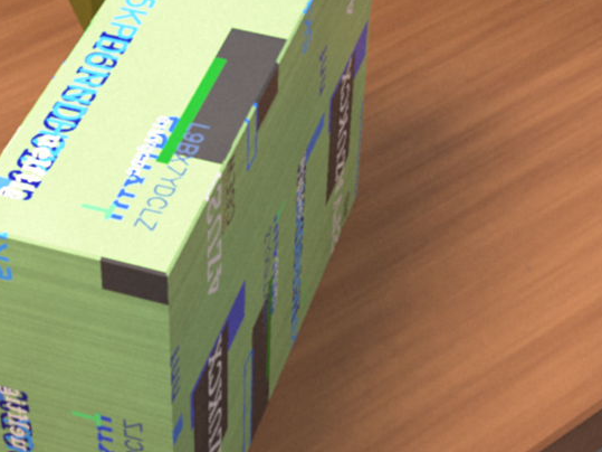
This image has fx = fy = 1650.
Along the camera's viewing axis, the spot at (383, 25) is 0.73 metres out.
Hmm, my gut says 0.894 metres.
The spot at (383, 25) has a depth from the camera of 0.73 metres.
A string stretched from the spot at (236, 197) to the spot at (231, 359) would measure 0.063 metres.
